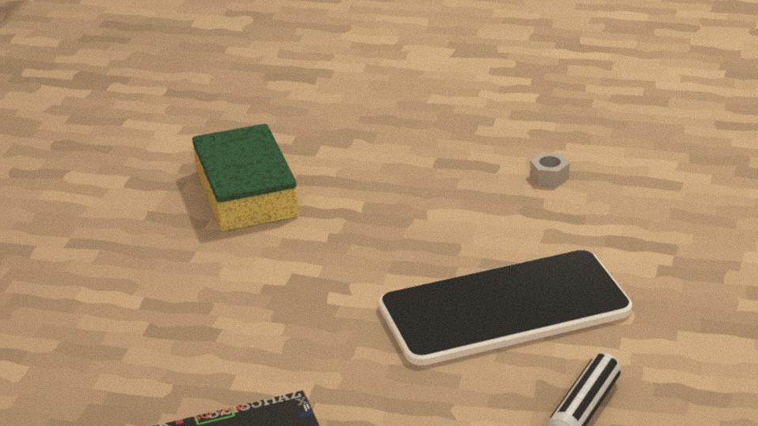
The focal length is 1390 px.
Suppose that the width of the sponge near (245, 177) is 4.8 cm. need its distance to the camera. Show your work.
True size ≈ 4.8 cm (as stated)
Edges: (202, 185), (289, 168)
Size in the image = √((289 - 202)² + (185 - 168)²) = 89 px
Depth = focal length · true size / size in the image = 1390 · 4.8 / 89 = 75.0 cm
